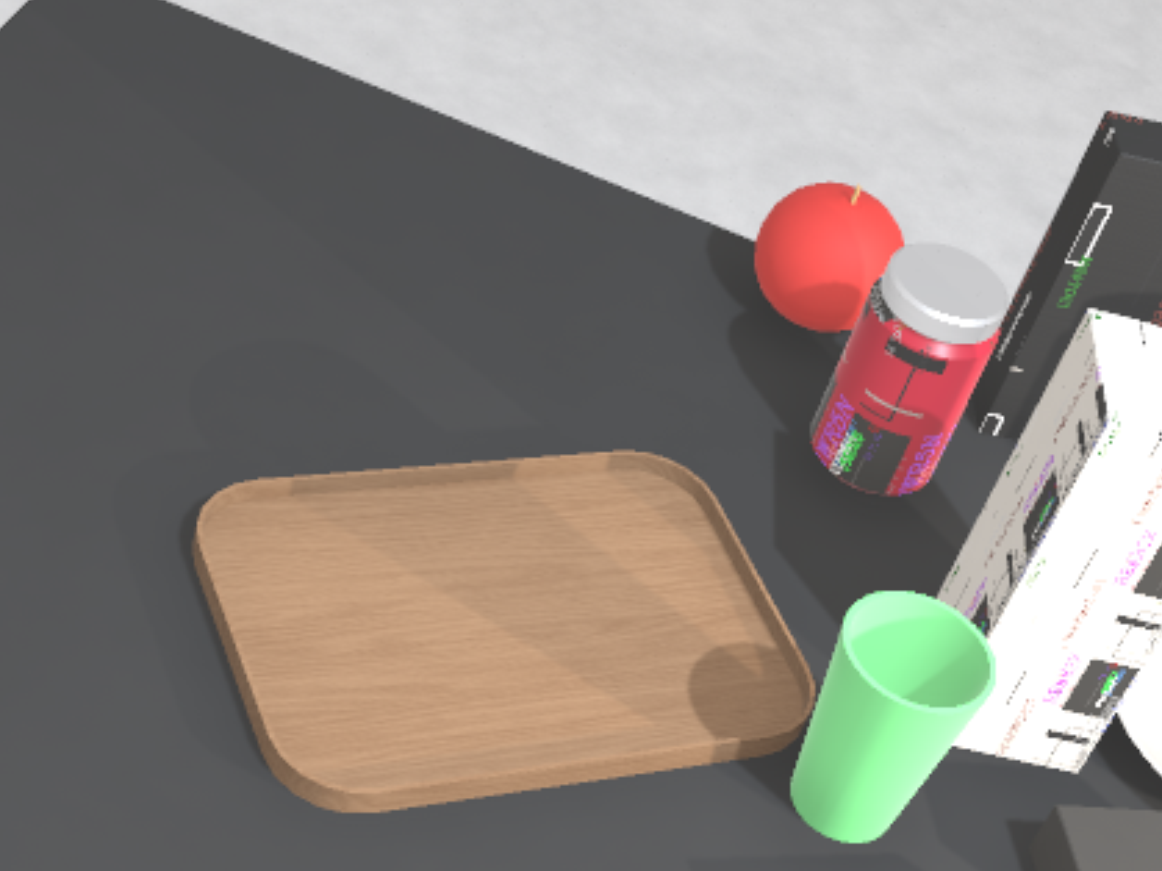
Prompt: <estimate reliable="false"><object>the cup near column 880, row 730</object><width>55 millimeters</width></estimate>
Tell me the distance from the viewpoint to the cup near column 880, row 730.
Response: 937 millimeters

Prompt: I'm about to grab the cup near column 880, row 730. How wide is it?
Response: 56 millimeters

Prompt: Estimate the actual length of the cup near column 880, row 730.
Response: 107 millimeters

